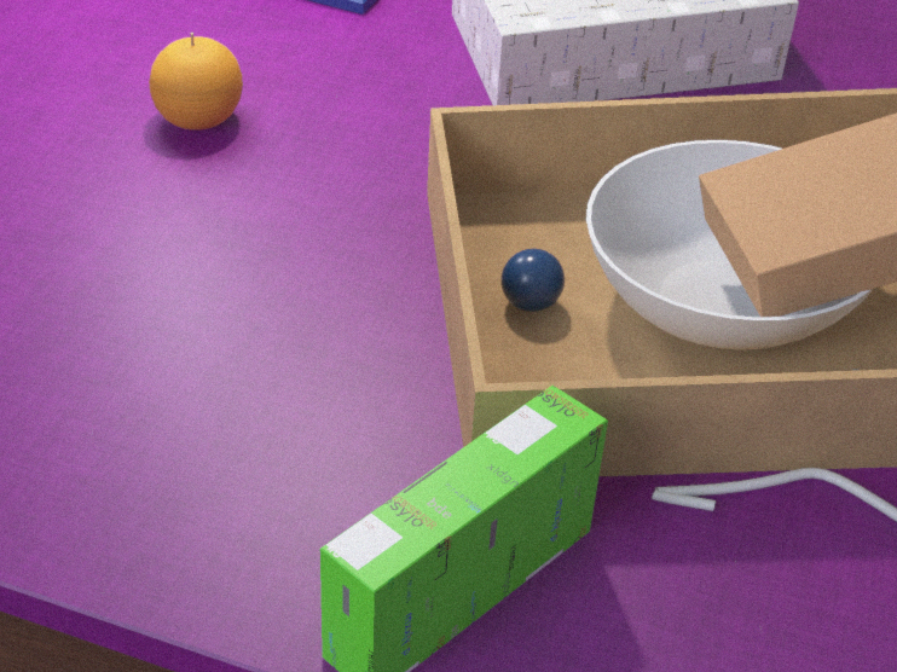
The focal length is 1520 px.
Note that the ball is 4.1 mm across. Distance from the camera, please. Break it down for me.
4.1 mm can't be right, so I'll go by the picture.
True size ≈ 4.1 cm
Edge pixels: (501, 280), (563, 280)
Size in pixels = 563 - 501 = 62 px
Depth = focal length × true size / size in pixels = 1520 × 4.1 / 62 = 100.5 cm
